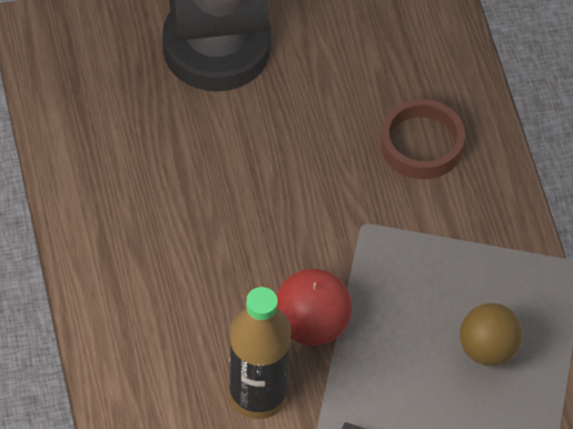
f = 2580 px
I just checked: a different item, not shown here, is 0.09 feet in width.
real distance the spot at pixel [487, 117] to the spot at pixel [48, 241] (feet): 1.7
